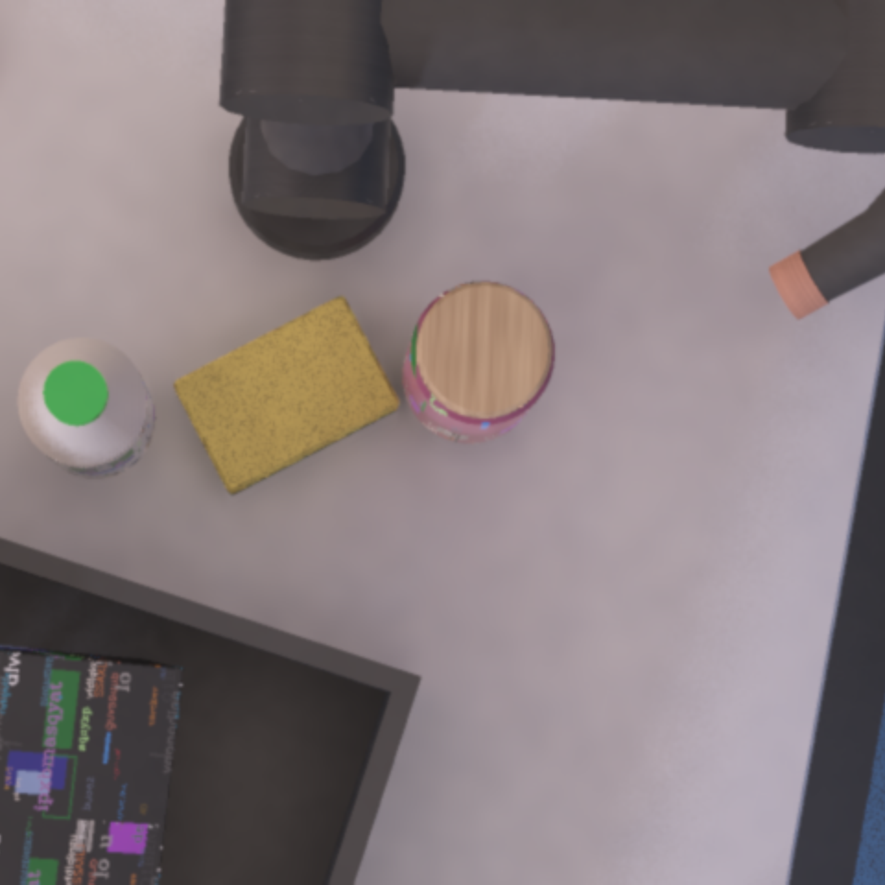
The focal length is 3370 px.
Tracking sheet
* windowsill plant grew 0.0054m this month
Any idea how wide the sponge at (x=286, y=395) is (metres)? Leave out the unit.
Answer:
0.06
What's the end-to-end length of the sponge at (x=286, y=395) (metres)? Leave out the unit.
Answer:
0.1
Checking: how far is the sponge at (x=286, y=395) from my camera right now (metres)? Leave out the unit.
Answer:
1.7
